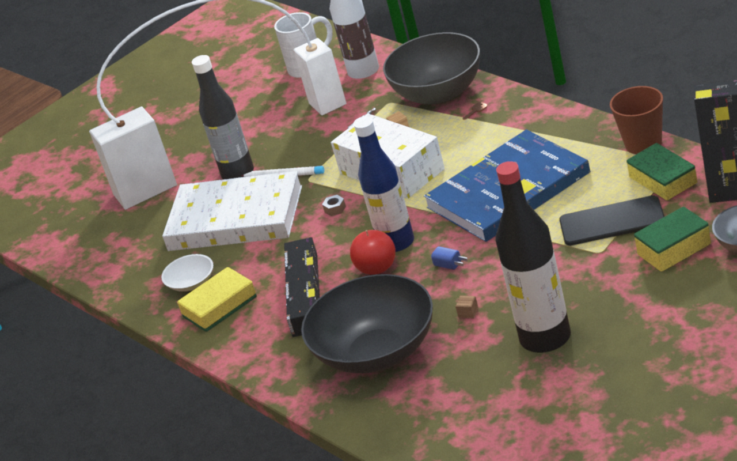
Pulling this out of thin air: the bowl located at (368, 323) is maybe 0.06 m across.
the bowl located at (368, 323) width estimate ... 0.19 m
